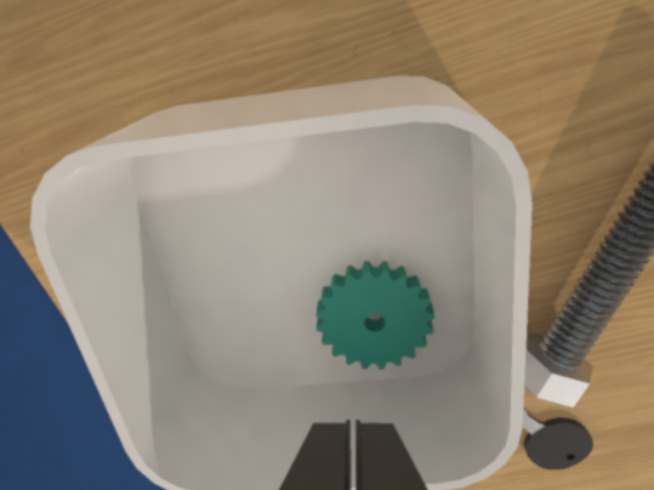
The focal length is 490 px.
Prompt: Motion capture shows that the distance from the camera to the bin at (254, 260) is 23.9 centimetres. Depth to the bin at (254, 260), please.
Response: 23.9 centimetres

